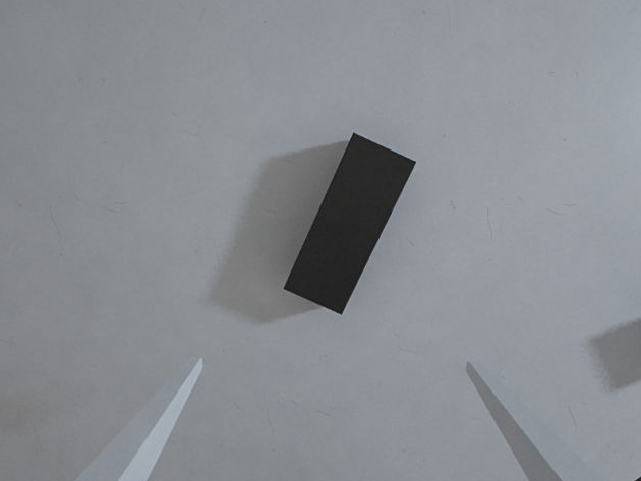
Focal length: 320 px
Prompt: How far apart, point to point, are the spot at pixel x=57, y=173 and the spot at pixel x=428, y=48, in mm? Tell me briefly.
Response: Approximately 263 mm.

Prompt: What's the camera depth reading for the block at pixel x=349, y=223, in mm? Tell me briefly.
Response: Somewhere near 194 mm.

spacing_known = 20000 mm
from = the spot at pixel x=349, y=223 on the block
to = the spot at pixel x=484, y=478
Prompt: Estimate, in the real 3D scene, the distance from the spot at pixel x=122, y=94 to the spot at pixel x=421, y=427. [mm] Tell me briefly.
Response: Looks like 317 mm.

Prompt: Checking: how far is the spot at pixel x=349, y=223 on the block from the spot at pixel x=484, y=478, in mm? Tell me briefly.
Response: That 20000 mm doesn't fit this picture. I'd estimate 225 mm.

